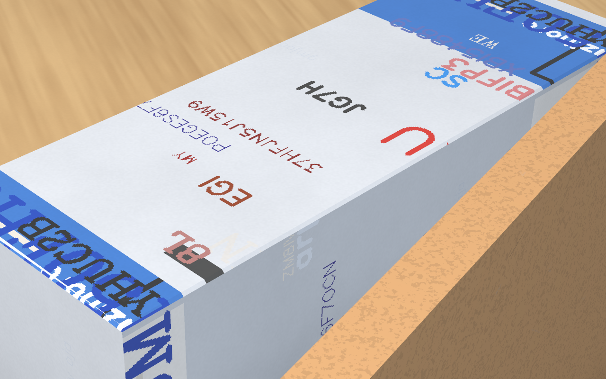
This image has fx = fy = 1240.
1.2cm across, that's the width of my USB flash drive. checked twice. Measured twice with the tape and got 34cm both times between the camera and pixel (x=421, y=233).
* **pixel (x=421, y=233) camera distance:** 34cm
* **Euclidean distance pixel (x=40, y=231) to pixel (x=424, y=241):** 12.1cm
